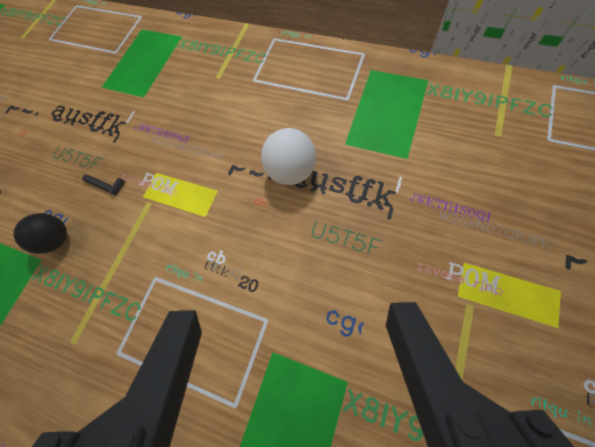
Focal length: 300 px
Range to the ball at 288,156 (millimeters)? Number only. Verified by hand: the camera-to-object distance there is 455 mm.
455
